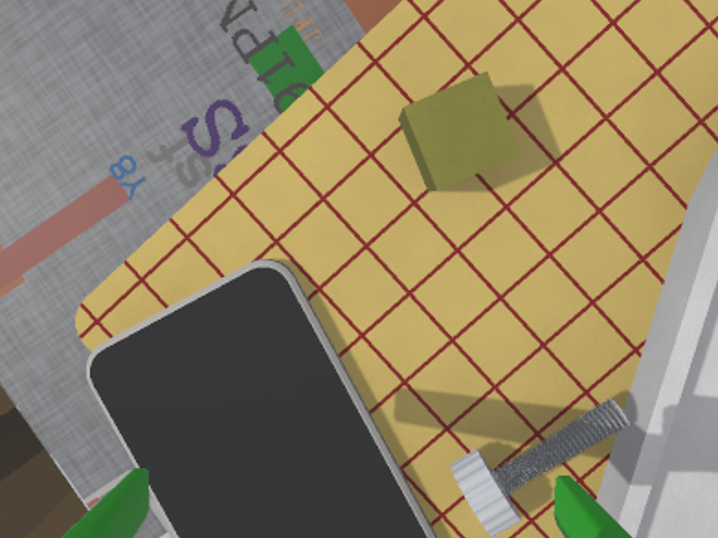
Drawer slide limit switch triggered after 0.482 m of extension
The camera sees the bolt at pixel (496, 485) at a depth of 0.193 m.
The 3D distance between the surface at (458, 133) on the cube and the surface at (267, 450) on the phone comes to 0.115 m.
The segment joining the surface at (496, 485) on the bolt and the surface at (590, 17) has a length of 0.145 m.
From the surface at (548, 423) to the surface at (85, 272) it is 0.16 m.
